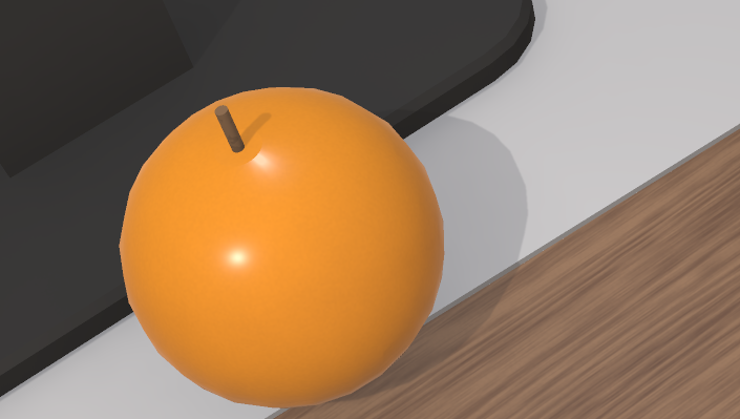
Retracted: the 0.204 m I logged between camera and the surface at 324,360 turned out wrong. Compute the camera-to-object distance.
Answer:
Roughly 0.238 m.
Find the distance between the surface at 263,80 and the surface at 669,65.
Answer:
Roughly 0.1 m.
